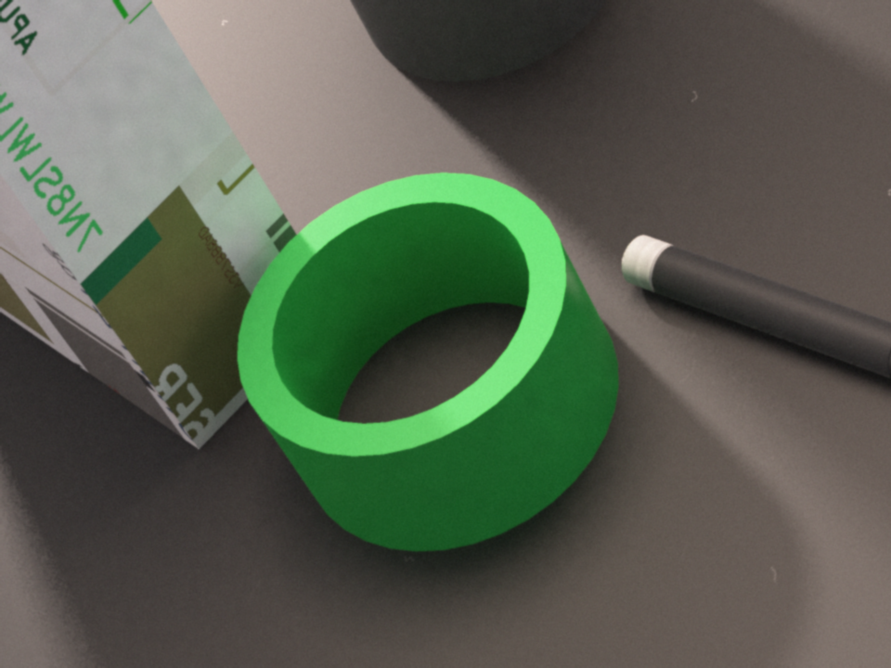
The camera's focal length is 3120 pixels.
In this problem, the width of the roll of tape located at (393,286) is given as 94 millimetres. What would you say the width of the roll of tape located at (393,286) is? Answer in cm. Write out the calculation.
Actual size: about 9.4 cm (your figure)
There's nothing to calculate: the width is 9.4 cm.
